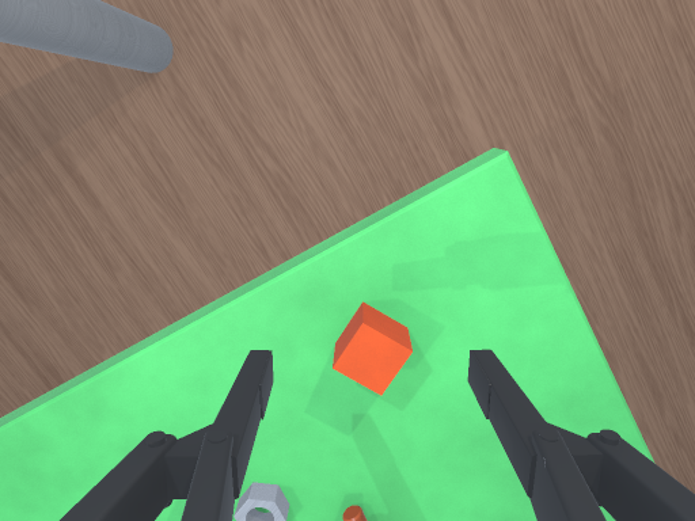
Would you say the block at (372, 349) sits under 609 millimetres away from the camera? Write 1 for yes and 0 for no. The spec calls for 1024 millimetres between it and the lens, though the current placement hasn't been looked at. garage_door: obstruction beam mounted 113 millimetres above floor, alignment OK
1
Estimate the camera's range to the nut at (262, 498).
Approximately 278 millimetres
